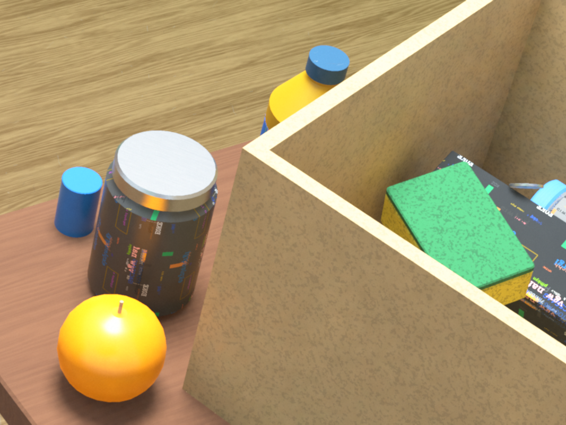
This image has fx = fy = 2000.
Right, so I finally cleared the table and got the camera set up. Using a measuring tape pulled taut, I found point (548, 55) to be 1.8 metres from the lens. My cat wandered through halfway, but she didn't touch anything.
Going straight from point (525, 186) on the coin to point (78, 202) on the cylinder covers 0.38 metres.
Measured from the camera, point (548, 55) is 1.8 metres away.
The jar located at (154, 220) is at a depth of 1.6 metres.
